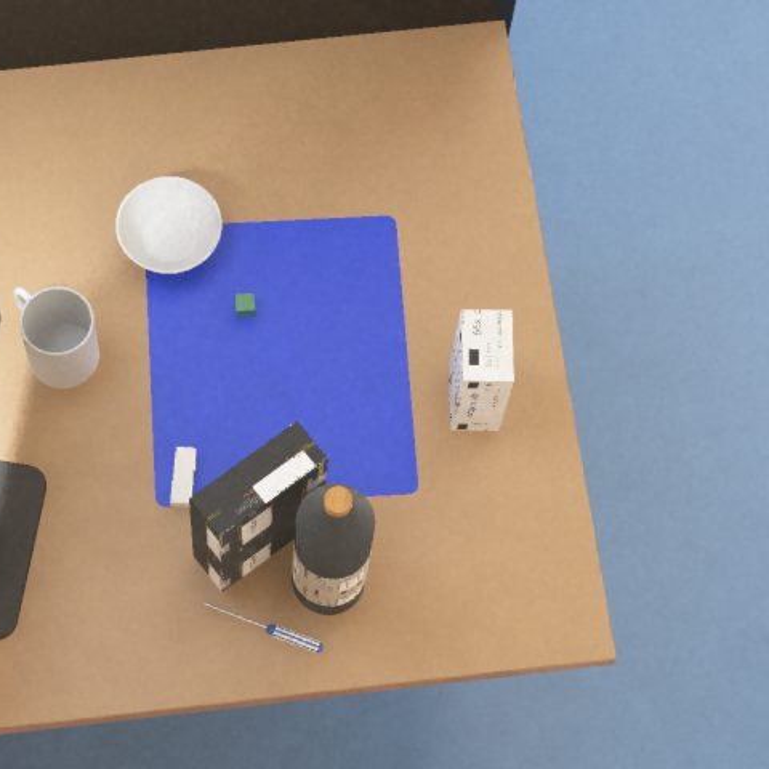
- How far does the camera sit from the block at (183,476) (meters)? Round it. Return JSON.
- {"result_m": 2.8}
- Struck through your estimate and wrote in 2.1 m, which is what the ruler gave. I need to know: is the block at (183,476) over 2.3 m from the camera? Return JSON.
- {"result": false}
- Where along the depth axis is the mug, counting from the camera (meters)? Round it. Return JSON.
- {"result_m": 2.2}
